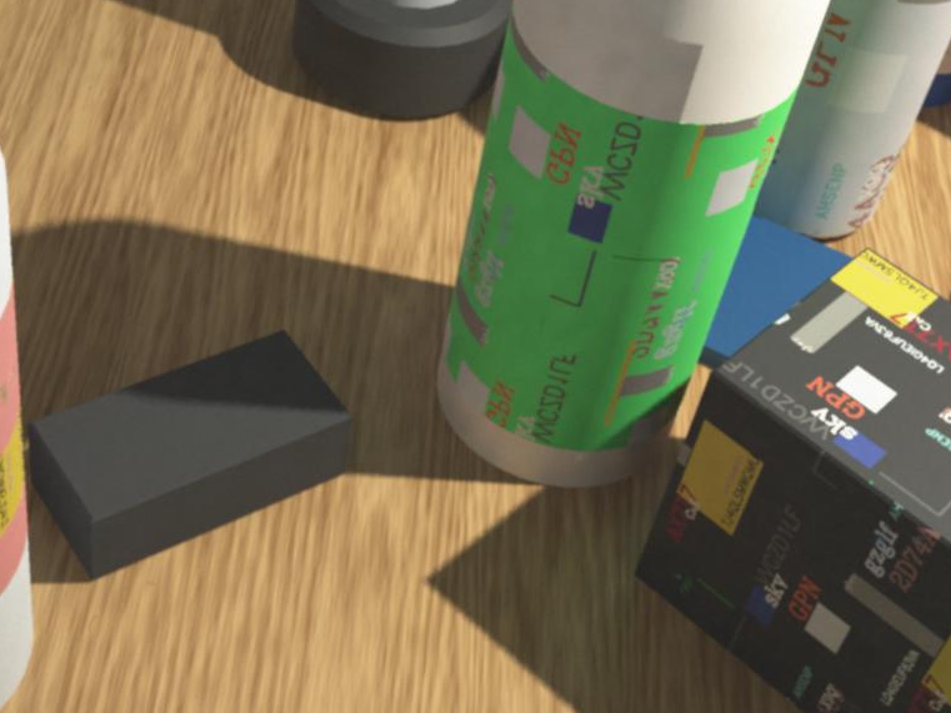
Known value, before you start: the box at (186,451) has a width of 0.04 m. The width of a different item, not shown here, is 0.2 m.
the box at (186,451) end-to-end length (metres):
0.07
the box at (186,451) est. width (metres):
0.04
